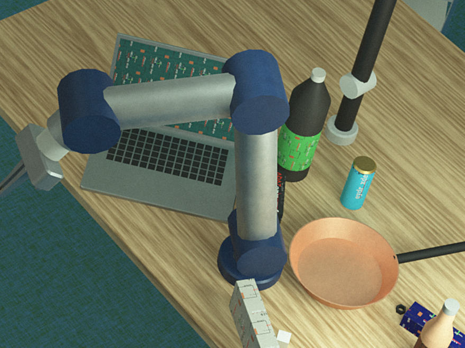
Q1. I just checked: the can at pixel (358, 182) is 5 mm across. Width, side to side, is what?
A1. 5 mm can't be right. It looks like about 5 centimeters.

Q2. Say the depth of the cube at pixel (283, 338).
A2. Approximately 273 centimeters.

